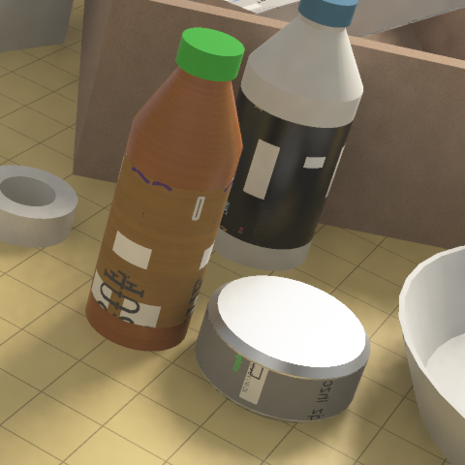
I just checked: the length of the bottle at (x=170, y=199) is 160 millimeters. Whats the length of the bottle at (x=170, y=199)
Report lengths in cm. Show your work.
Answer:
True size = 16.0 cm (your figure)
There's nothing to calculate: the length is 16.0 cm.
